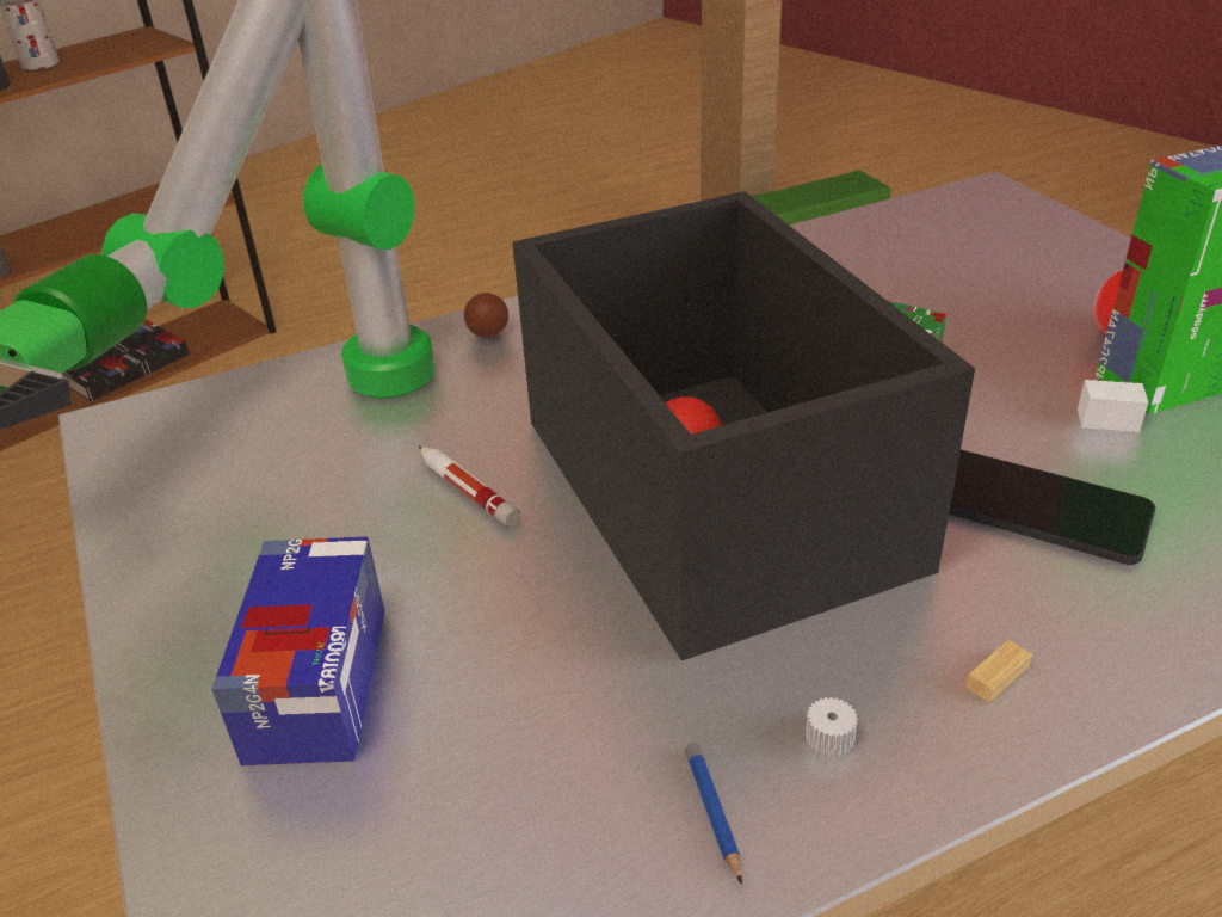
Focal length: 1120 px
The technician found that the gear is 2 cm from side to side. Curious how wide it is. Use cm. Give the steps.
Actual size ≈ 2.0 cm (your figure)
No estimate is needed, so the answer is 2.0 cm.
